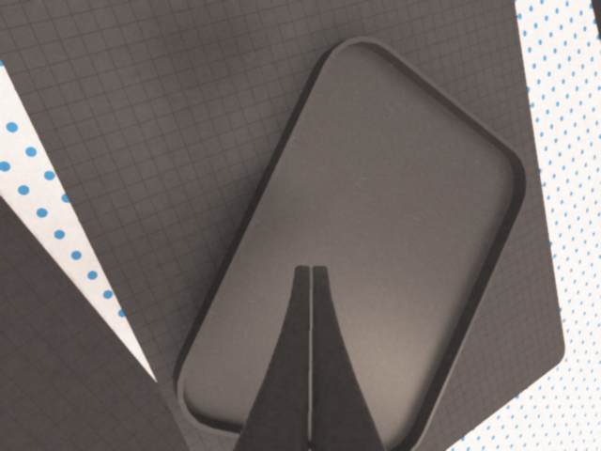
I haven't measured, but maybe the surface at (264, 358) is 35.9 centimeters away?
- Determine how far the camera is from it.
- Roughly 32.6 centimeters.
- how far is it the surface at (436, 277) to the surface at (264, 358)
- Roughly 16.4 centimeters.
